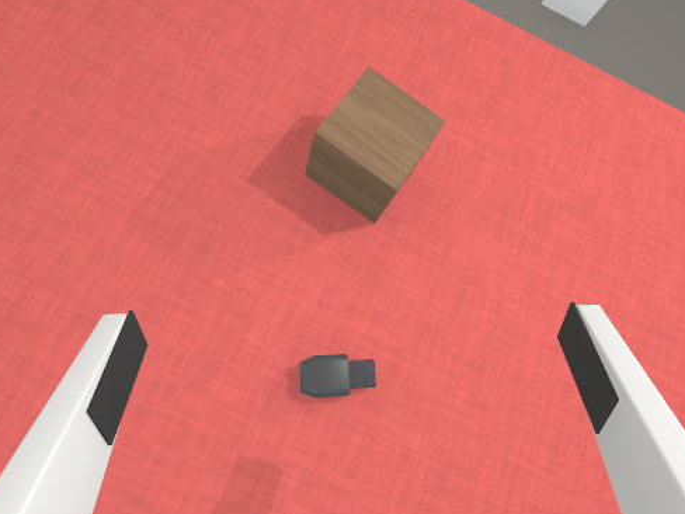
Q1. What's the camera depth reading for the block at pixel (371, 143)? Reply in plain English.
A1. I'd estimate 21.5cm.

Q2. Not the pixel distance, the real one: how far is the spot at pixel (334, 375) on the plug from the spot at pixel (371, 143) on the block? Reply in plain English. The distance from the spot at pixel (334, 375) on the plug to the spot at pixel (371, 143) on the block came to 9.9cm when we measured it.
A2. 9.9cm

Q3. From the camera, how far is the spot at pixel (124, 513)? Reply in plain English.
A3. It's 19.9cm away.

